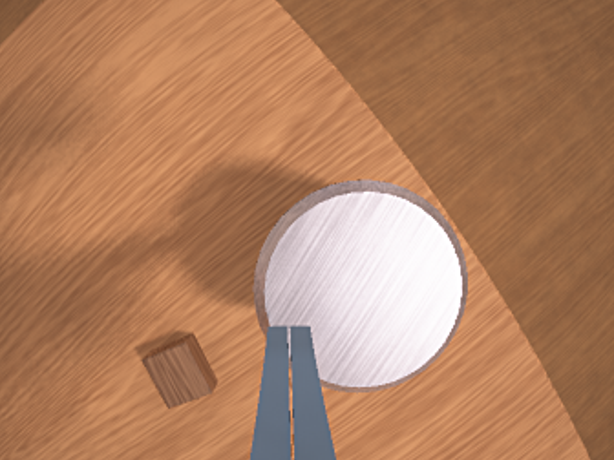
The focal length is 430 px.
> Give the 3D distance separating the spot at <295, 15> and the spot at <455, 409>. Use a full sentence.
A straight line from the spot at <295, 15> to the spot at <455, 409> would be 83.2 cm long.
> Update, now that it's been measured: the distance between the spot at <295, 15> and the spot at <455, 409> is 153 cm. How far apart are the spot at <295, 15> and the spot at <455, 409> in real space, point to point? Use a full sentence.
A string stretched from the spot at <295, 15> to the spot at <455, 409> would measure 153 cm.
